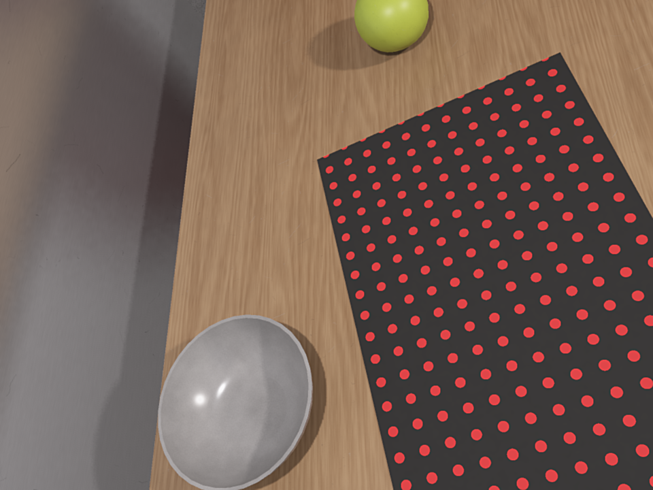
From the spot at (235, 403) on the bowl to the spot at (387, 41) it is 388 mm.
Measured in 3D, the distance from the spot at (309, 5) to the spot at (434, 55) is 202 mm.
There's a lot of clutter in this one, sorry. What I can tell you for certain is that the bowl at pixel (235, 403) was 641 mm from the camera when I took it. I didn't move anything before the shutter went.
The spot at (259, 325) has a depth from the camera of 626 mm.
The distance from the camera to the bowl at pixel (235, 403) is 641 mm.
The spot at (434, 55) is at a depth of 739 mm.
